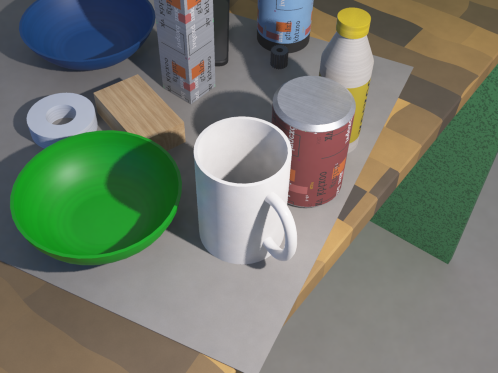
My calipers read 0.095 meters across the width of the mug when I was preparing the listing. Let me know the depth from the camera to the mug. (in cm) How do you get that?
Physical size = 9.5 cm (as stated)
Edges: (196, 193), (288, 187)
Size in pixels = sqrt((288 - 196)^2 + (193 - 187)^2) = 92 px
Focal length: about 660 px
Distance from the camera = focal length * physical size / size in pixels = 660 * 9.5 / 92 = 68.2 cm
